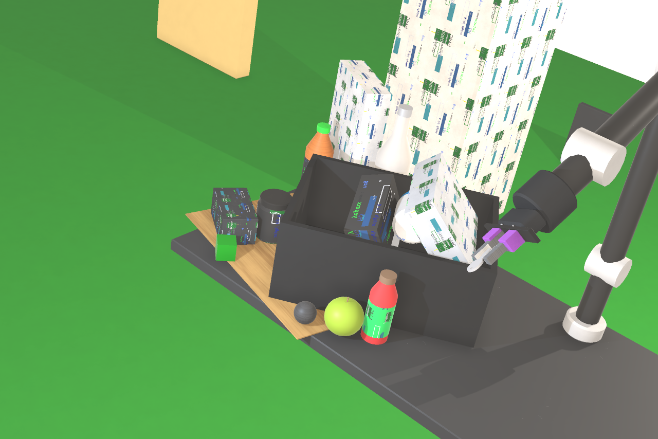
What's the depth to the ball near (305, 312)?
The camera is 1.55m from the ball near (305, 312).

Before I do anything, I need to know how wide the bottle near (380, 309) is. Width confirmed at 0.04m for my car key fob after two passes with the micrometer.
It's about 0.05m across.

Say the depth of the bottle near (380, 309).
About 1.52m from the camera.

